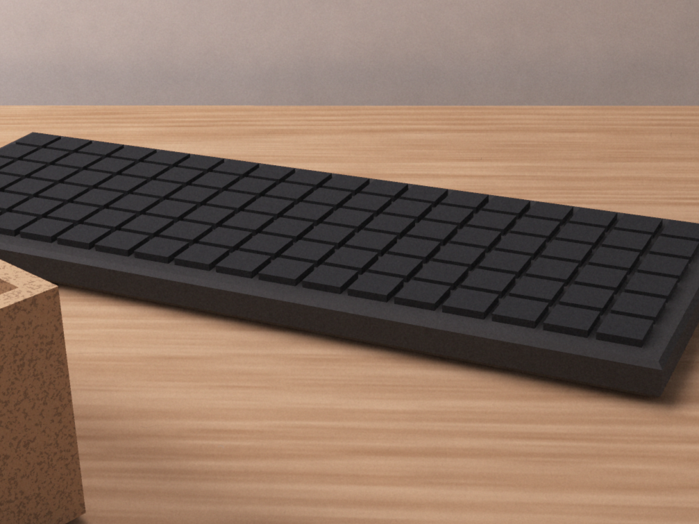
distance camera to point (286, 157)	70.5 cm.
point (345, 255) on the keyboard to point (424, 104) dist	31.7 cm.
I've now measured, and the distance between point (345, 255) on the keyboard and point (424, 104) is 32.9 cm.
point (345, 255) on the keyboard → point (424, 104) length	32.9 cm.
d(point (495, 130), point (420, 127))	4.3 cm.
